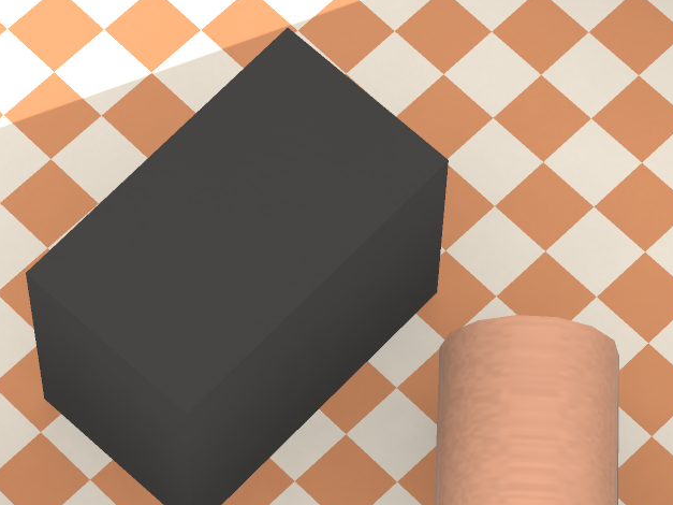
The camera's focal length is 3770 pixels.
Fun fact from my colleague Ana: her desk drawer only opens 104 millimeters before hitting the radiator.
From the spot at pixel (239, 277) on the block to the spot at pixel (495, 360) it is 43 millimeters.
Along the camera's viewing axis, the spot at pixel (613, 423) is 555 millimeters out.
